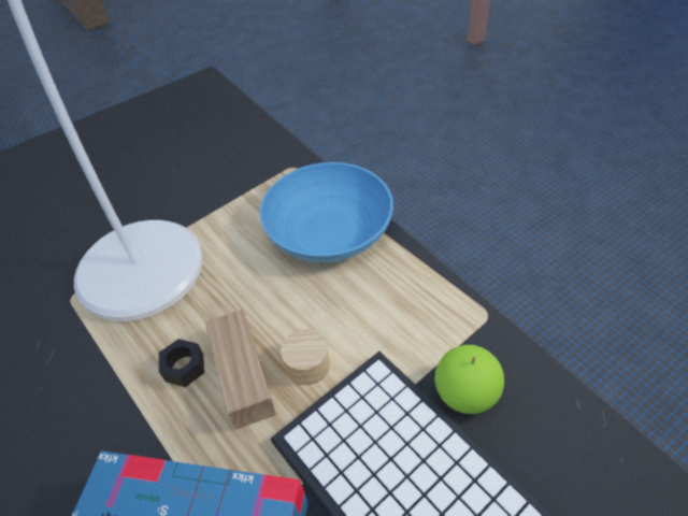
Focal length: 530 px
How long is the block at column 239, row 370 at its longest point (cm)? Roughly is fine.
11 centimetres.
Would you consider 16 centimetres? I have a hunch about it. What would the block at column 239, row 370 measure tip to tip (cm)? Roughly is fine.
11 centimetres.
